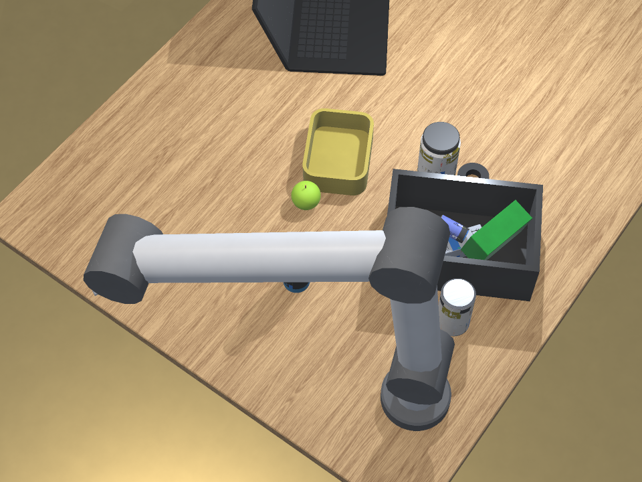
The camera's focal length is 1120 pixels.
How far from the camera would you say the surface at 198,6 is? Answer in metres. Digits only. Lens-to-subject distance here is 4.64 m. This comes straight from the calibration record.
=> 4.64
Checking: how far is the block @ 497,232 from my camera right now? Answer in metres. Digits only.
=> 2.83
